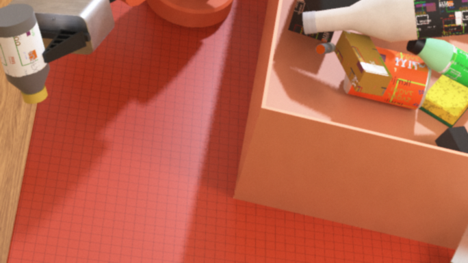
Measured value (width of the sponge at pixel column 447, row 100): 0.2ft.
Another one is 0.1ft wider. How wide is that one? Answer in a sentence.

It works out to 0.3ft.

